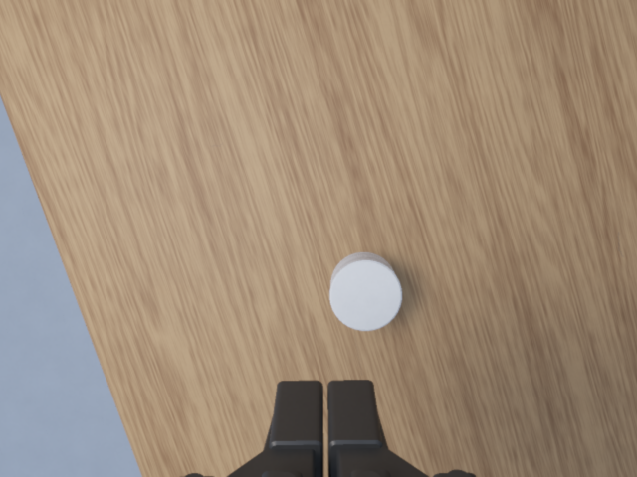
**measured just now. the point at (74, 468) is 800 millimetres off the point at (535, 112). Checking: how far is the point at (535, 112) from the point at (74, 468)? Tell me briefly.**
No need to estimate: it's 800 millimetres.

